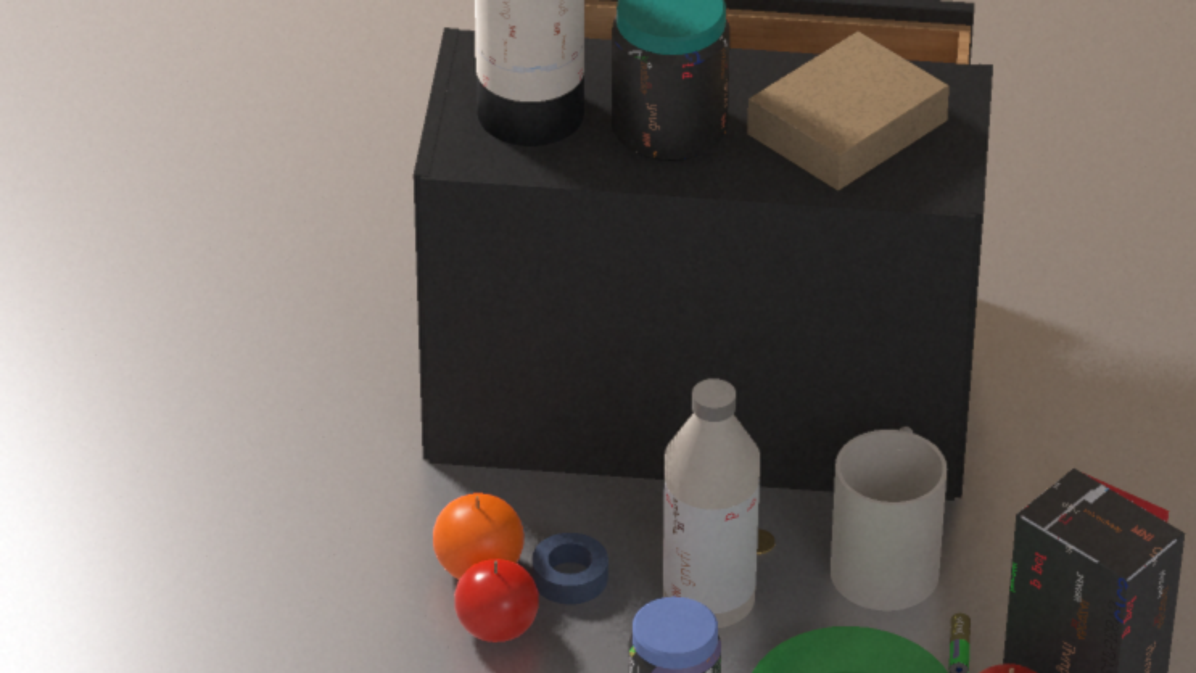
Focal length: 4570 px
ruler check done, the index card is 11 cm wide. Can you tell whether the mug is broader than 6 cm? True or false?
True.
